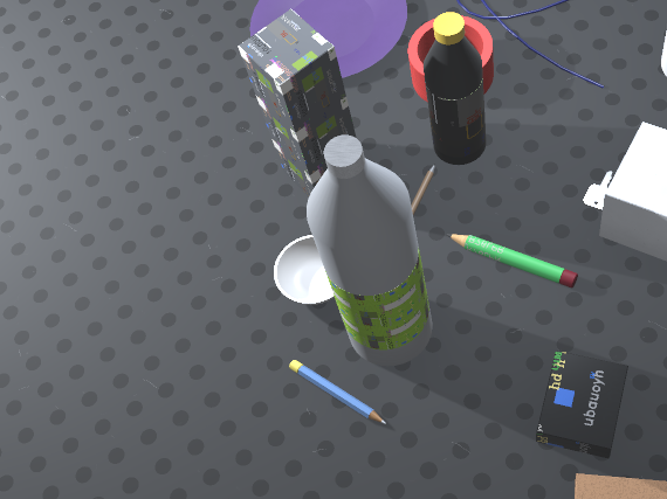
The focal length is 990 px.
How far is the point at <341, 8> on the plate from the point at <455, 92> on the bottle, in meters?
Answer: I'd say 0.311 meters.
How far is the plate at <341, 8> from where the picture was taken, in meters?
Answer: Somewhere near 1.243 meters.
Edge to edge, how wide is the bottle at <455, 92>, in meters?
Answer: roughly 0.057 meters
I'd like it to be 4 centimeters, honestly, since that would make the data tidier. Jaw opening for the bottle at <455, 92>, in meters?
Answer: Just about 0.057 meters.
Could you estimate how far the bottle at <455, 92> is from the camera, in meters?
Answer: About 1.005 meters.
